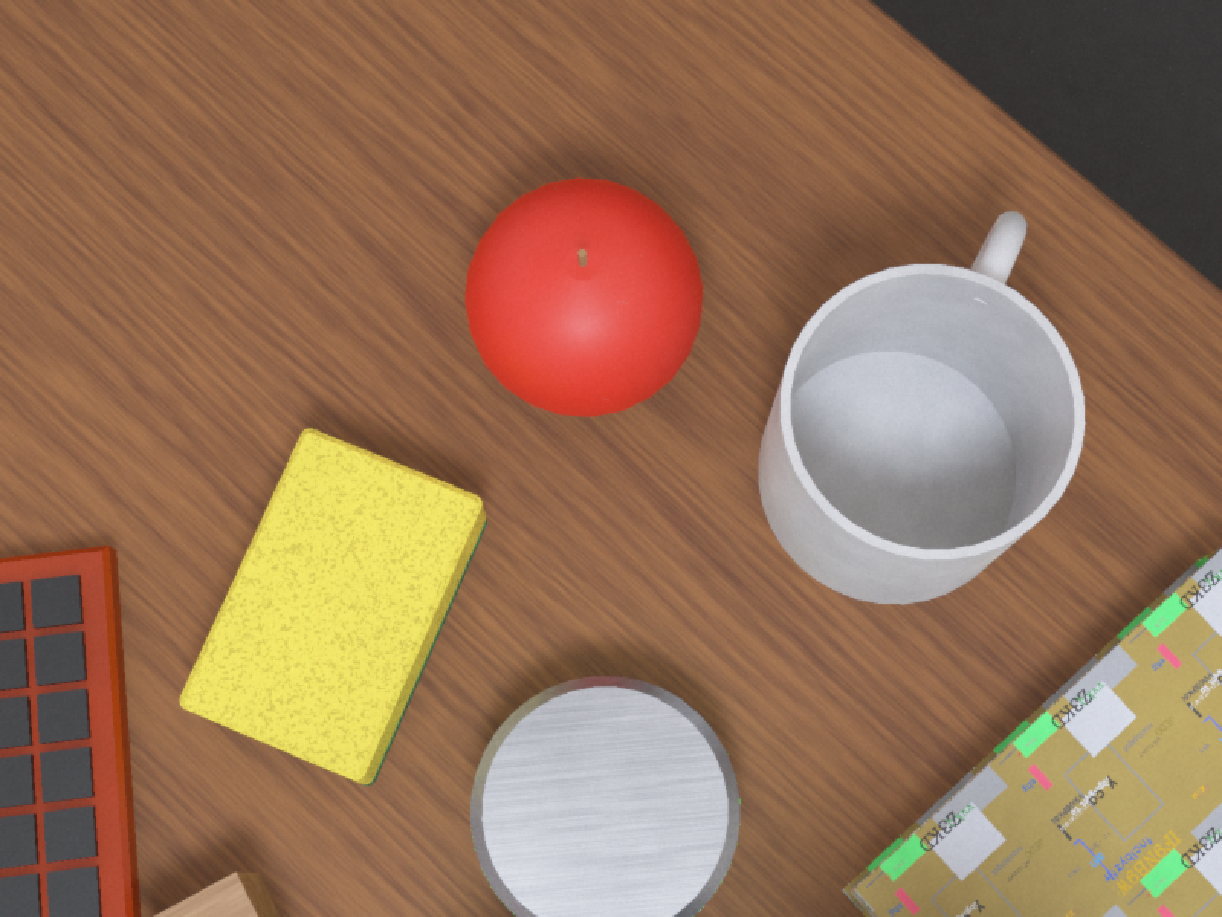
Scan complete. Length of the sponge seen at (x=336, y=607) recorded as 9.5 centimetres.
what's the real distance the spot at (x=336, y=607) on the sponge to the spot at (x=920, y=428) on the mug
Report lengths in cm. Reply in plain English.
I get 20 centimetres.
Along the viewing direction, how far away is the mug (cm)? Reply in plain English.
63.1 centimetres from the camera.
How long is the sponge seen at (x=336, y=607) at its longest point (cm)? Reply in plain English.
9.5 centimetres.
